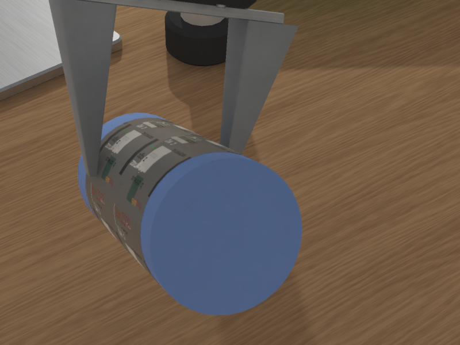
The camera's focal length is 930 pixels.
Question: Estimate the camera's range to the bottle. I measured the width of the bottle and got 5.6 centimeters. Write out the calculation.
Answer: True size ≈ 5.6 cm (from the question)
Edge pixels: (137, 260), (242, 154)
Apparent size = √((242 - 137)² + (260 - 154)²) = 149 px
Distance from the camera = focal length × true size / apparent size = 930 × 5.6 / 149 = 35.0 cm
